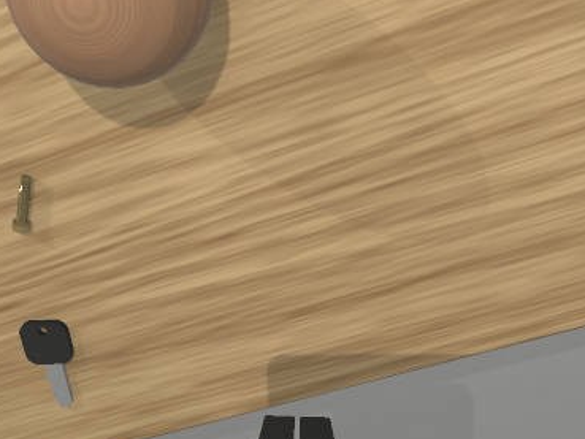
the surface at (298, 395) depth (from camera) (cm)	32.4
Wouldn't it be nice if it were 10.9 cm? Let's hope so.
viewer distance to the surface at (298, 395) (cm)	32.4
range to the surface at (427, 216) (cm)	28.6
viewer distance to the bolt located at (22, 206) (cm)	29.3
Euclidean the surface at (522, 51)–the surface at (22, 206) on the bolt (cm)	17.5
